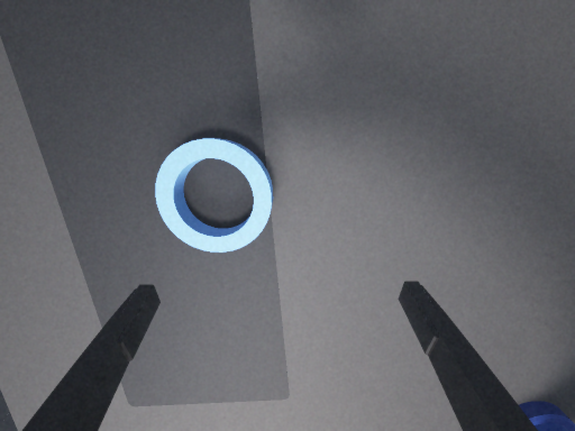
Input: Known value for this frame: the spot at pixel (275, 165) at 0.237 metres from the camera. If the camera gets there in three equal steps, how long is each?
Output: 0.079 metres
